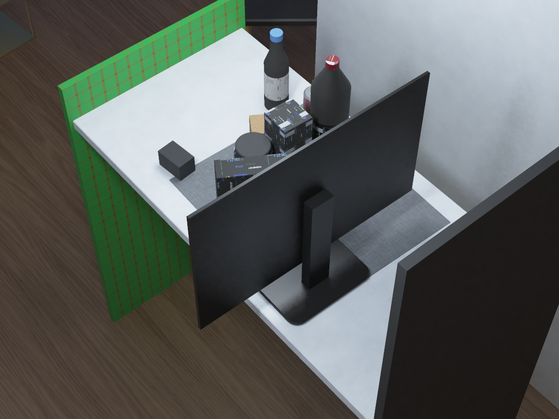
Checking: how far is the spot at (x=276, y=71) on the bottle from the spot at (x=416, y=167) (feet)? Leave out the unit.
2.3
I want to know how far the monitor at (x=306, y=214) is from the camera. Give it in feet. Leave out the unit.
6.7
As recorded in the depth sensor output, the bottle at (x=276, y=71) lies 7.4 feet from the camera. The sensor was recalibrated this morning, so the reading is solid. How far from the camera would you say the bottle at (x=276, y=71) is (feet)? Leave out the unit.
7.4
